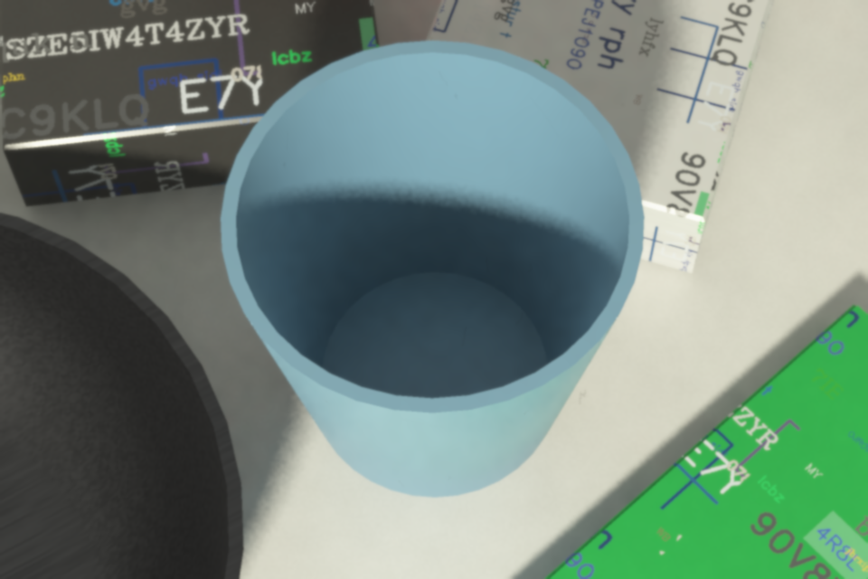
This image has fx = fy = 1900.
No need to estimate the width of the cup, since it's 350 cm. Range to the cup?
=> 45.1 cm
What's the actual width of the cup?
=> That 350 cm doesn't fit this picture. I'd estimate 8.3 cm.
